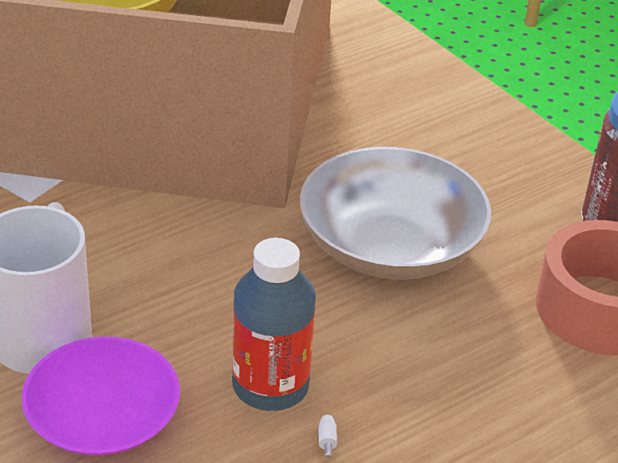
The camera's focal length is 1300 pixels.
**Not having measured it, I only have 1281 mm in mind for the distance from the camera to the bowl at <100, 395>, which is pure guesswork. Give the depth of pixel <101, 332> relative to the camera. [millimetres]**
Approximately 962 mm

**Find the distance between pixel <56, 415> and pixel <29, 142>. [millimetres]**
Approximately 281 mm

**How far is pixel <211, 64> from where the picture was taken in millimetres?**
Approximately 1004 mm

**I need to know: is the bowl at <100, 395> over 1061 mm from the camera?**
No

